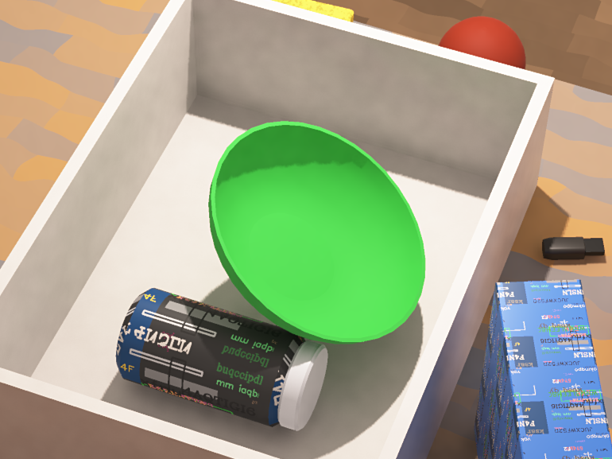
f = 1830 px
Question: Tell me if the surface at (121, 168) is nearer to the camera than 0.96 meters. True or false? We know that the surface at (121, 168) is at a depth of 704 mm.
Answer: true

